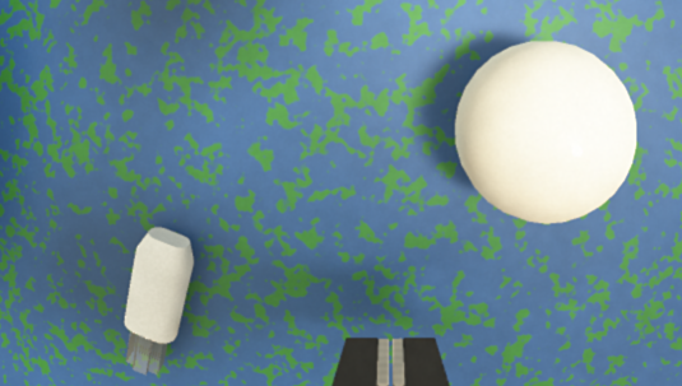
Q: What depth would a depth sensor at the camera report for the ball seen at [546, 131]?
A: About 9.5cm from the camera.
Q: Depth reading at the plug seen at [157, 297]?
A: It's about 14.7cm away.
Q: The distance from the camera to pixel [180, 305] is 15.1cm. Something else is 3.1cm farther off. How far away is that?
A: It works out to 18.2cm.
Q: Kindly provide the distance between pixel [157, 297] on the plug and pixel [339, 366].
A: Straight line: 7cm.
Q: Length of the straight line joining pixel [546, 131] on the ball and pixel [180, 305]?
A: Straight line: 11.4cm.
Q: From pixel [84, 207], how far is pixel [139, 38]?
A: It comes to 5.5cm.
